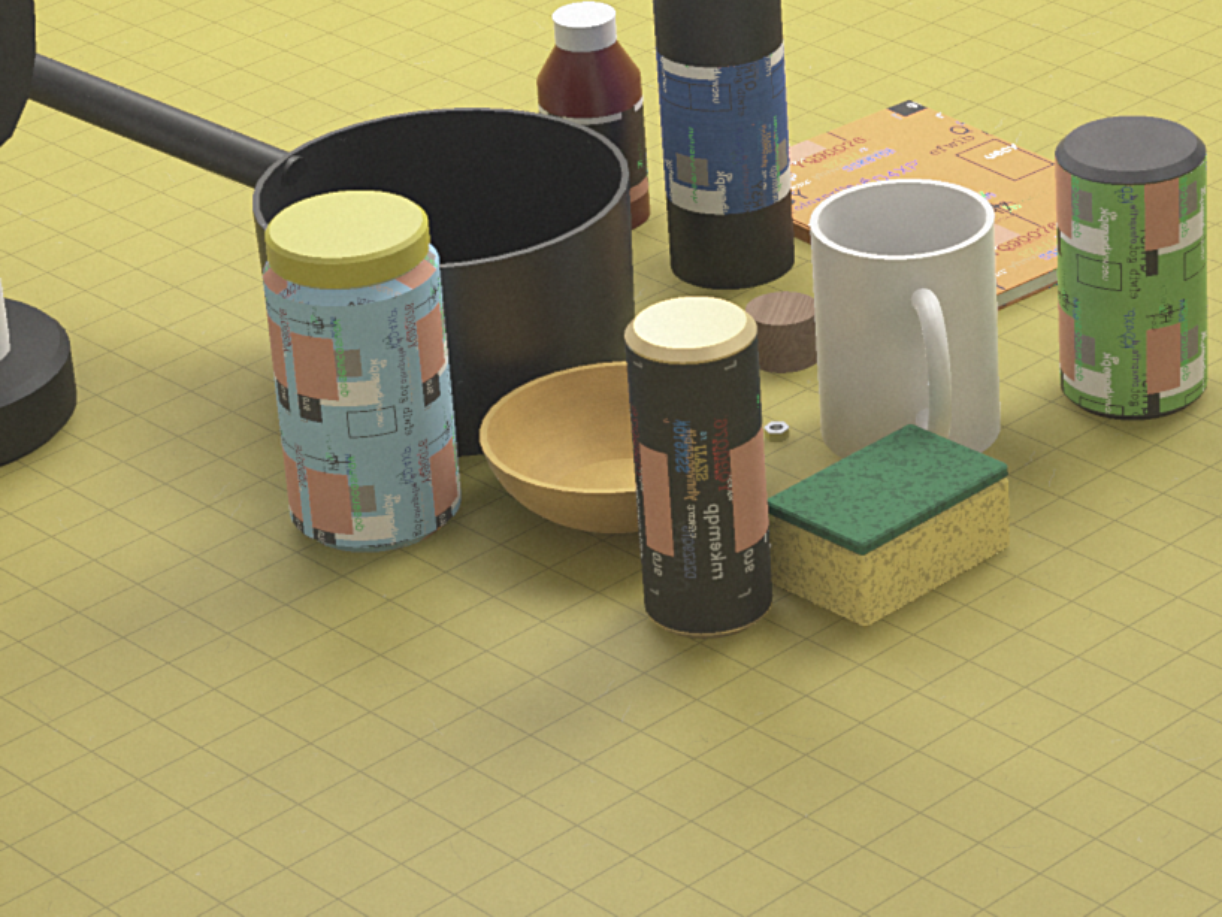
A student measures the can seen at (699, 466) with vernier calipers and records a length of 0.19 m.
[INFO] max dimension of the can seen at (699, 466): 0.19 m
